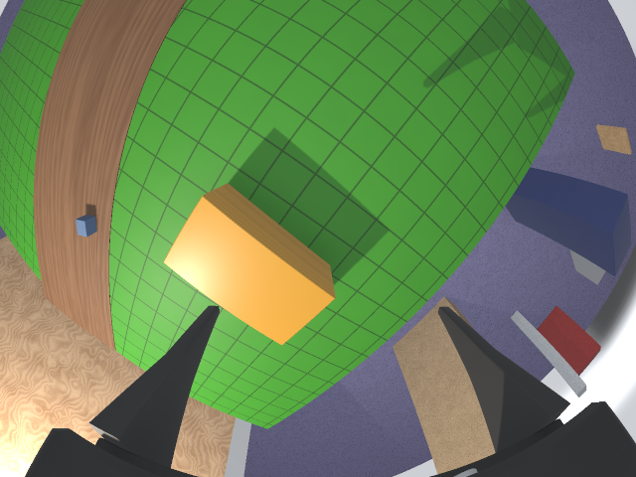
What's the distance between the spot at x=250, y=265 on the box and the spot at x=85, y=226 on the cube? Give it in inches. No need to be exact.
10
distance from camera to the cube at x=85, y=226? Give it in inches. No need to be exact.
9
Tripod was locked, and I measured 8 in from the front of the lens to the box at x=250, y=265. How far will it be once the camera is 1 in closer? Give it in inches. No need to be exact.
7
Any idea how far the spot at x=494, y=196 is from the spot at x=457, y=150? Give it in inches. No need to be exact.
3
